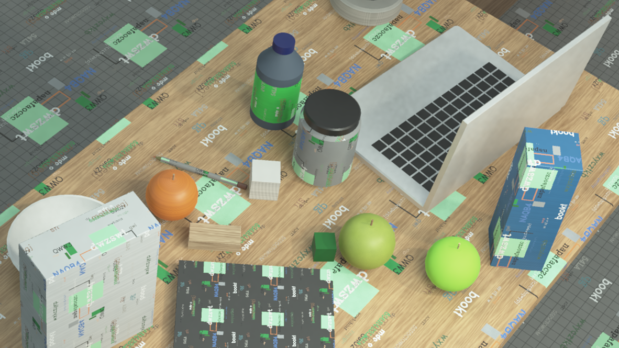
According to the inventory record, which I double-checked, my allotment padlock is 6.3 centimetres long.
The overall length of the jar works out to 13 centimetres.
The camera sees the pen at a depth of 192 centimetres.
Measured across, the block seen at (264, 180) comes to 4 centimetres.
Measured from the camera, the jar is 187 centimetres away.
